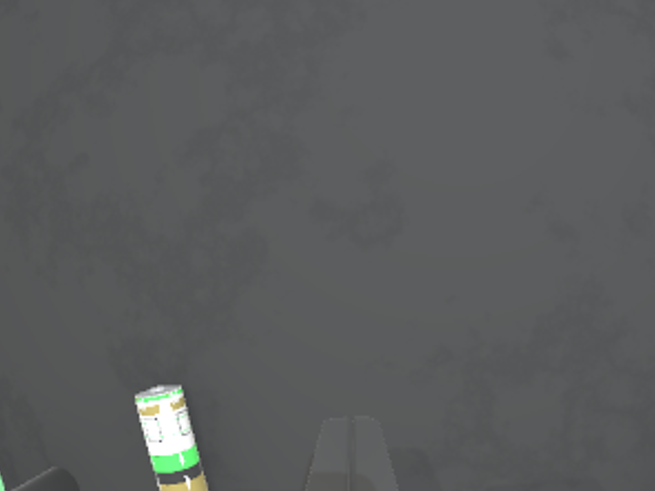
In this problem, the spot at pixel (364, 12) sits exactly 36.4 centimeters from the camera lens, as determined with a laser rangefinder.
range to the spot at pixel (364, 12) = 36.4 centimeters.
